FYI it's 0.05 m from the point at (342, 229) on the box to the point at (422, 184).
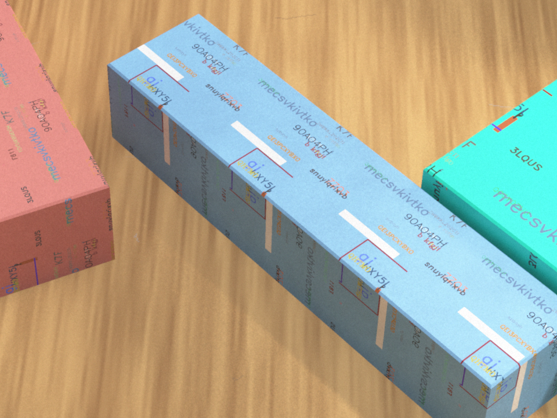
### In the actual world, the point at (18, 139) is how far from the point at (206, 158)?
0.09 m.

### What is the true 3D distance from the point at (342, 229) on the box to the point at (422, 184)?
0.05 m.

